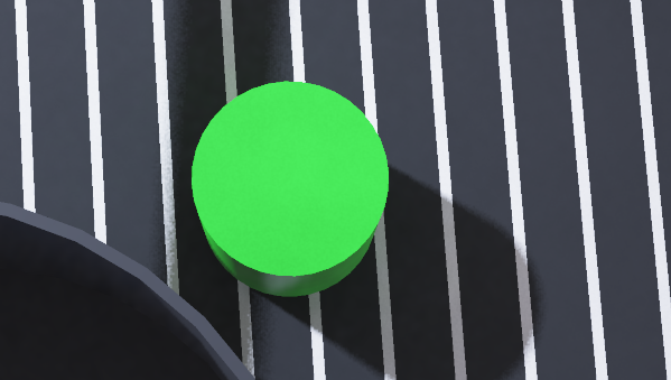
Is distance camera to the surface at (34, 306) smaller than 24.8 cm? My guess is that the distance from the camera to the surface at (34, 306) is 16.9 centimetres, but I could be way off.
no
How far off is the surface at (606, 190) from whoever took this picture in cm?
52
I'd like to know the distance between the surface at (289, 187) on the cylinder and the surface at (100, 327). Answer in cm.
8.3
